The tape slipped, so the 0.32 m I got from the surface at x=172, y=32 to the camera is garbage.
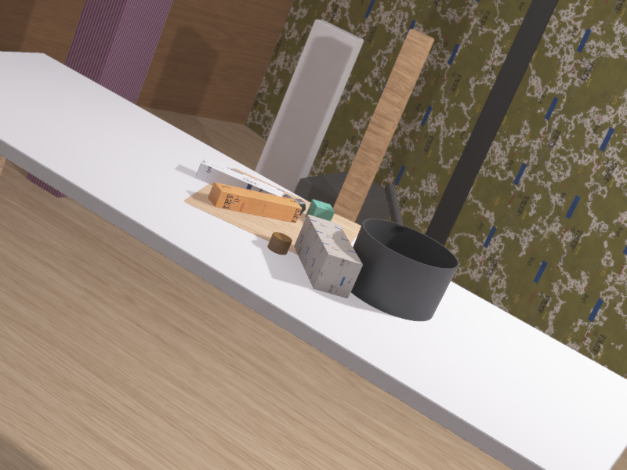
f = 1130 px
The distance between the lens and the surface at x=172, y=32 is 5.97 m.
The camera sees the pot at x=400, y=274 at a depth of 2.07 m.
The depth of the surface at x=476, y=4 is 5.41 m.
